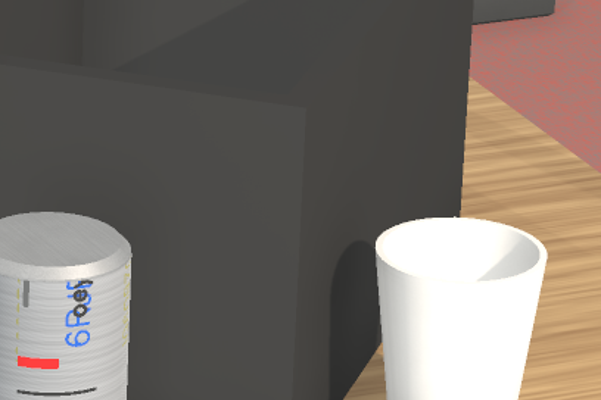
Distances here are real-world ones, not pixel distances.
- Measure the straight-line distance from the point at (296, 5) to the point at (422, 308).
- About 0.29 m apart.
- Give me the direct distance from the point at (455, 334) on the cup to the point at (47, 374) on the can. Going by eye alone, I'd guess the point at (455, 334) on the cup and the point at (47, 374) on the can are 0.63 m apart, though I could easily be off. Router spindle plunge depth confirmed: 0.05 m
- ~0.19 m
